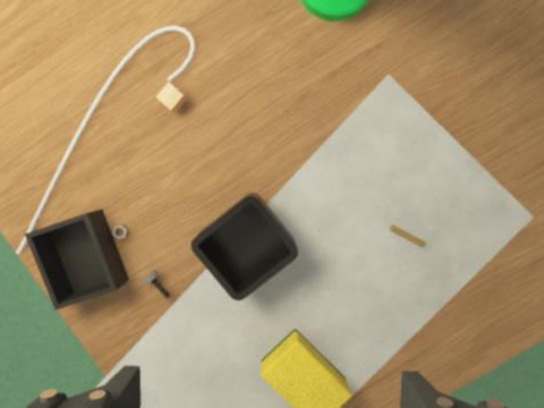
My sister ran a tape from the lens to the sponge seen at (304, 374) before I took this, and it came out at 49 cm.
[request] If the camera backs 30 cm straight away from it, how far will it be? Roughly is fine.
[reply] Going by the figure you gave, it's 79 cm.
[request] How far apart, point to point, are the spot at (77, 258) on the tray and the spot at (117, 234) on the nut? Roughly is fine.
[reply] Straight line: 6 cm.
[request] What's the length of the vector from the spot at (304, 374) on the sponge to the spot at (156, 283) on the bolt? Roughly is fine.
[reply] 22 cm
